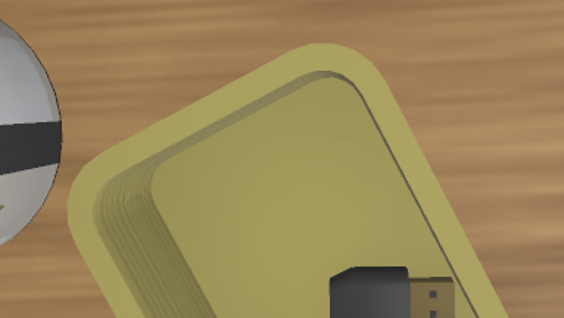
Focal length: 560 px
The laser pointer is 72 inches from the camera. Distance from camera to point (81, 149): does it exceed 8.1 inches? no
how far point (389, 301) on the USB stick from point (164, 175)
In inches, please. Looks like 2.8 inches.
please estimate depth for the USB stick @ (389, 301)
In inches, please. 5.7 inches.
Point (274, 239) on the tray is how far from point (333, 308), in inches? ~1 inch
